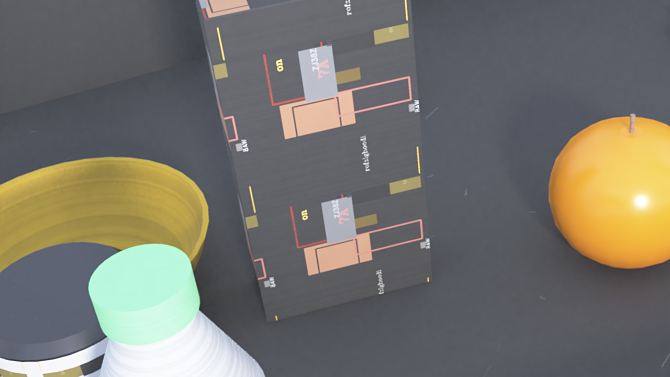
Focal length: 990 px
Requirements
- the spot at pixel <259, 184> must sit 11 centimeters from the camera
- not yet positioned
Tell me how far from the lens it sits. The camera is 47.8 centimeters from the spot at pixel <259, 184>.
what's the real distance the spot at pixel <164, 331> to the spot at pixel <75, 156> Straight line: 43.2 centimeters.
